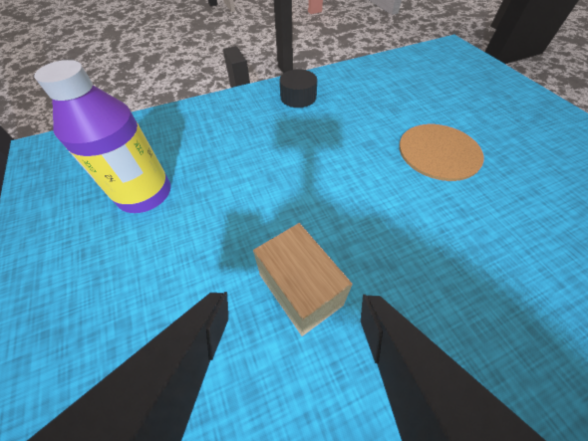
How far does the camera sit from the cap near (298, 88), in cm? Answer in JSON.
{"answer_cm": 36.9}
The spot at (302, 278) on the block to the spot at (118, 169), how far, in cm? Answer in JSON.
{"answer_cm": 18.4}
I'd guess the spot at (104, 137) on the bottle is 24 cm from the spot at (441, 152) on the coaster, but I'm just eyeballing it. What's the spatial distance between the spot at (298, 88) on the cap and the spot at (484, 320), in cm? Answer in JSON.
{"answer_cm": 32.7}
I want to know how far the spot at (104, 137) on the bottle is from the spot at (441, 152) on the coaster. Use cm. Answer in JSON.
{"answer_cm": 33.6}
